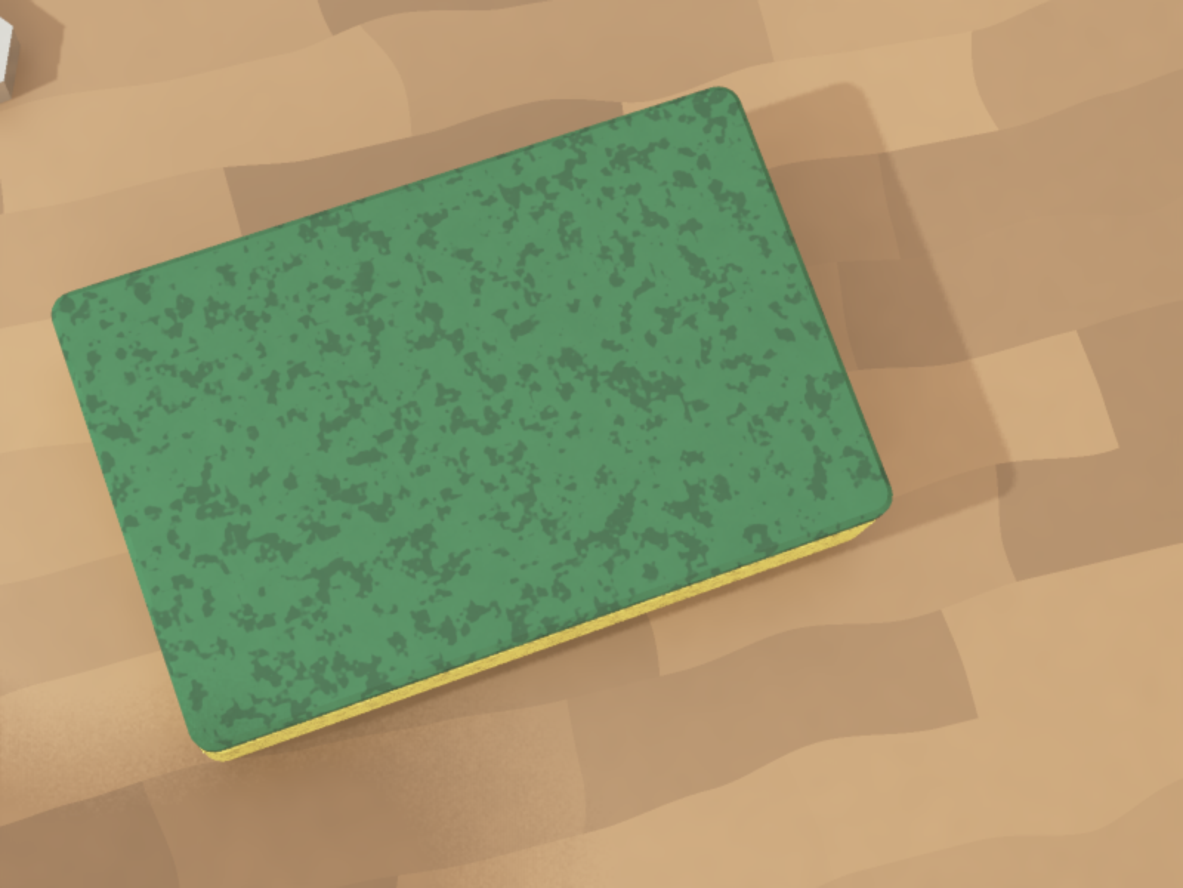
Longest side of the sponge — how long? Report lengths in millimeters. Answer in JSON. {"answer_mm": 110}
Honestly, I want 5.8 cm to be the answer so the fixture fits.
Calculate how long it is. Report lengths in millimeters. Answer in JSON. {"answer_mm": 110}
